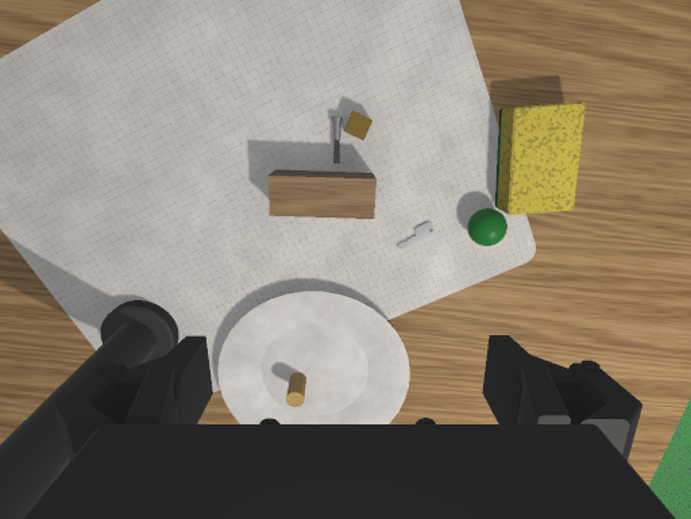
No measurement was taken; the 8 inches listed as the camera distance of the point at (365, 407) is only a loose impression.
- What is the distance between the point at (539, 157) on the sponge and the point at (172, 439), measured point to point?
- Measured point to point, the point at (539, 157) on the sponge and the point at (172, 439) are 16.9 inches apart.
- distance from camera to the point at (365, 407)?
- The range from the camera to the point at (365, 407) is 21.6 inches.
